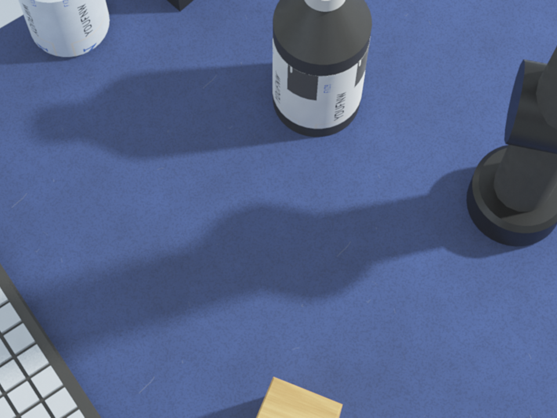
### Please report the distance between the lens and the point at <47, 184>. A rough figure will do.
0.84 meters

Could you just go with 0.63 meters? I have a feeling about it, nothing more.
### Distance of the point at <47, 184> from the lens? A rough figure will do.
0.84 meters

